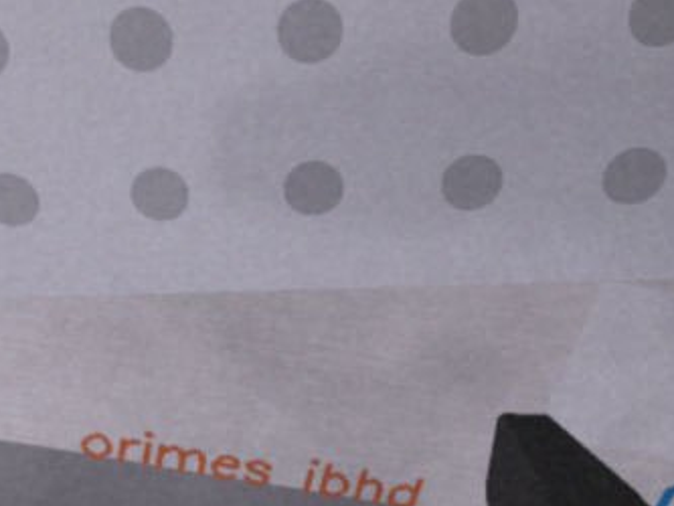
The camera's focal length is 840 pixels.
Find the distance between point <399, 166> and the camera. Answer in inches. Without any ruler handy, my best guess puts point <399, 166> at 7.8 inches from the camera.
I'd say 8.3 inches.
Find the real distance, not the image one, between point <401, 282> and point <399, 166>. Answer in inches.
The distance is about 1.3 inches.
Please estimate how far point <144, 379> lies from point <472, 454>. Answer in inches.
It's about 4 inches.
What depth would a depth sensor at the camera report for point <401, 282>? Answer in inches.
Close to 8.9 inches.
